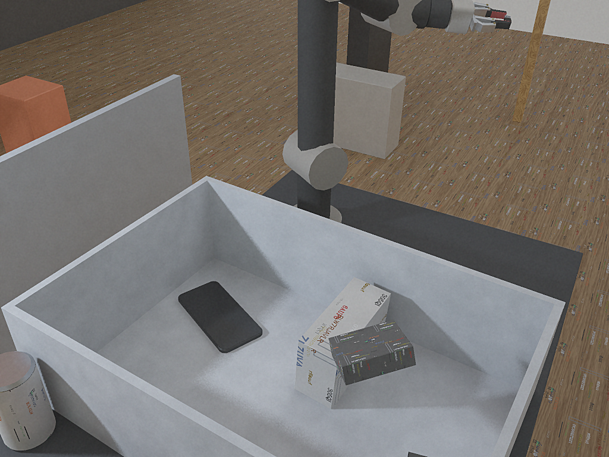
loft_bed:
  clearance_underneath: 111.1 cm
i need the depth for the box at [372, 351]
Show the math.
Actual size ≈ 9.4 cm
Opposite edges: (335, 362), (409, 340)
Size in the image = √((409 - 335)² + (362 - 340)²) = 77 px
Focal length ≈ 590 px
Depth = focal length · actual size / size in the image = 590 · 9.4 / 77 = 72.0 cm
